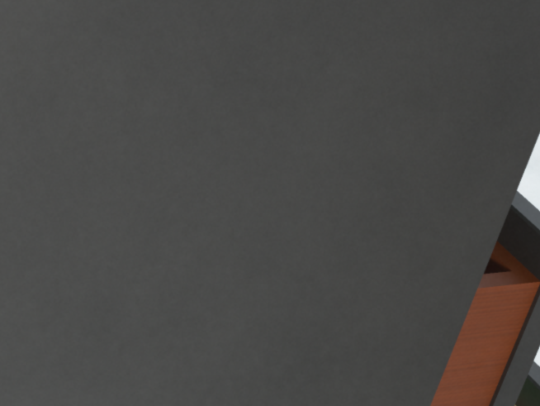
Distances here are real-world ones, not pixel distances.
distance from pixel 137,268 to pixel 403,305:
11.6 cm
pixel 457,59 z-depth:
62.4 cm
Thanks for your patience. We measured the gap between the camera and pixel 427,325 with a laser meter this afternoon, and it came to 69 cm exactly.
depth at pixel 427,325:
69 cm
